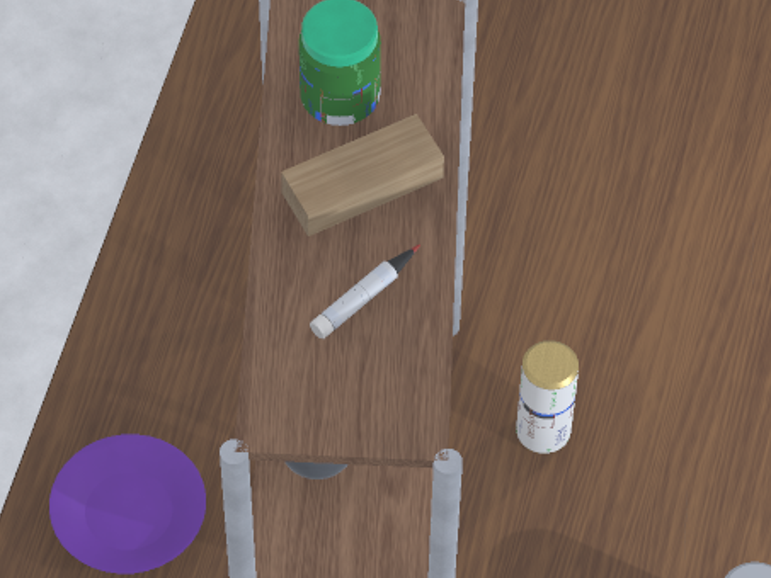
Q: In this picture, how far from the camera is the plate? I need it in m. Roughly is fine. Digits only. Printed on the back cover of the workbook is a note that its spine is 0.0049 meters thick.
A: 2.9
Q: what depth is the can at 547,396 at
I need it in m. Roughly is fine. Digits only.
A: 2.9
